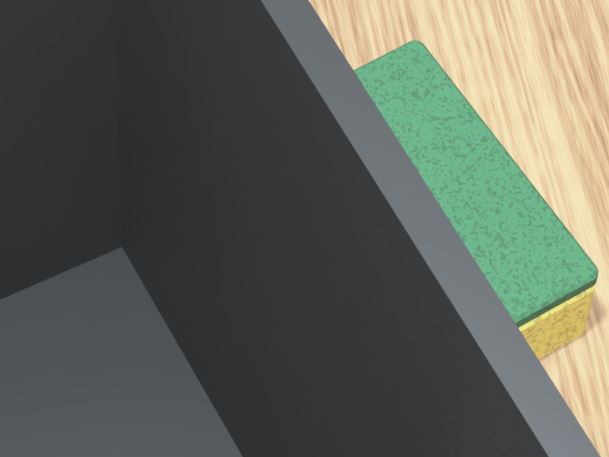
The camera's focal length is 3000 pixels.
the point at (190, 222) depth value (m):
0.77
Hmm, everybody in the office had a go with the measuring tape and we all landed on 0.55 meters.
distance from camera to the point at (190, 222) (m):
0.55
